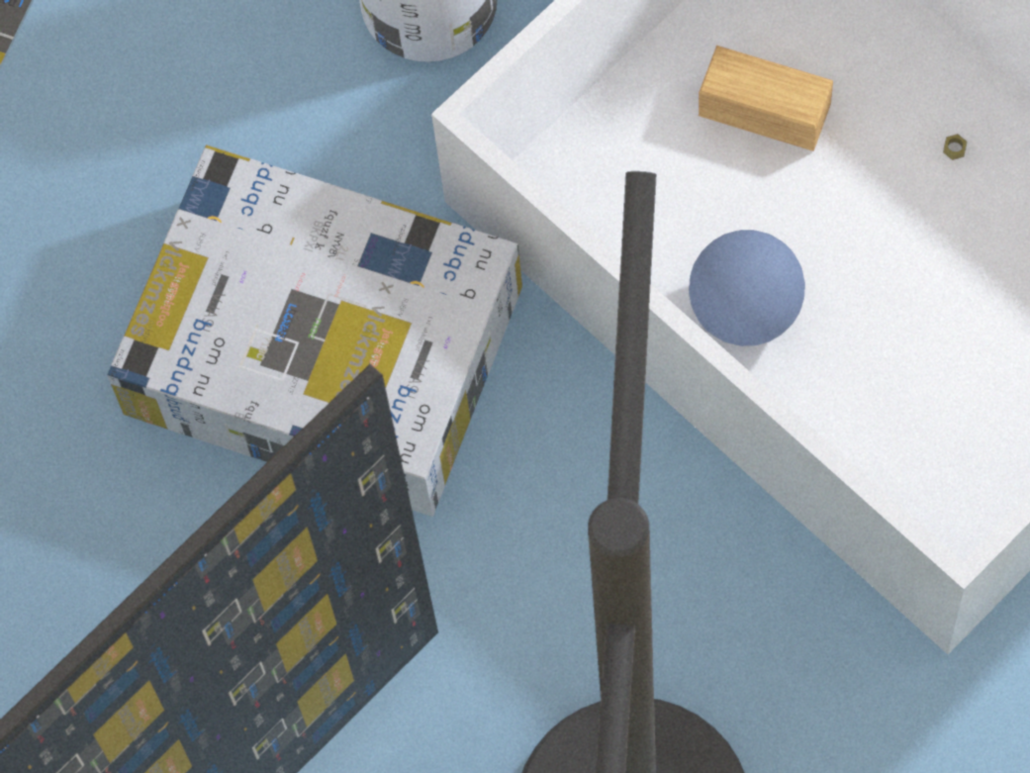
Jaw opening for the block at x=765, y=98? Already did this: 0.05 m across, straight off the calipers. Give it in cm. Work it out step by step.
Real span = 5.0 cm (given)
No estimate is needed, so the answer is 5.0 cm.
